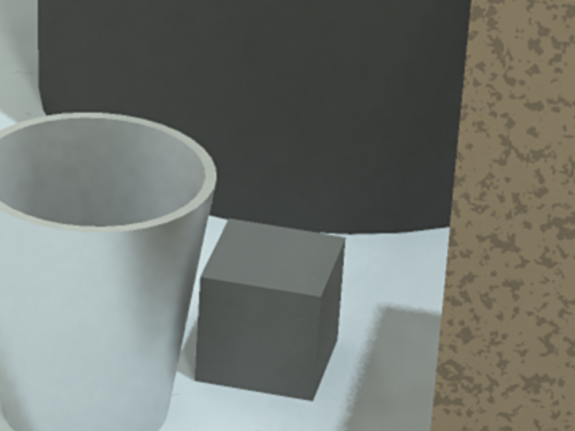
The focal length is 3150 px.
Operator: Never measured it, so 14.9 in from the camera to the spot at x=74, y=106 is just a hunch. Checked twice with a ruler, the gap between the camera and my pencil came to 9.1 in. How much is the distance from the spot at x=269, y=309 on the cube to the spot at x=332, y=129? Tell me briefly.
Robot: ~3.7 in
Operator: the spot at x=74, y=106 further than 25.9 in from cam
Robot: Yes
